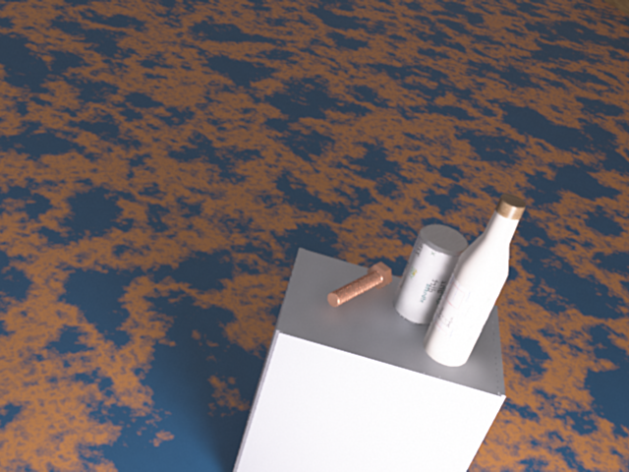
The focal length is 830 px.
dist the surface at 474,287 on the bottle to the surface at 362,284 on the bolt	7 inches
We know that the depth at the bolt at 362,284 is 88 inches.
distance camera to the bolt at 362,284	88 inches
